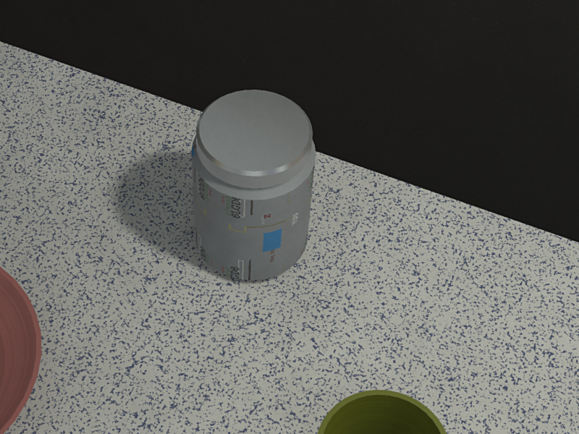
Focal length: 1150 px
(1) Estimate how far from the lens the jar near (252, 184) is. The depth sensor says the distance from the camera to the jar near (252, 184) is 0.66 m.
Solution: 0.66 m
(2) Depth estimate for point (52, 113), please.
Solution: 0.819 m
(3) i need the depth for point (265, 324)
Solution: 0.718 m
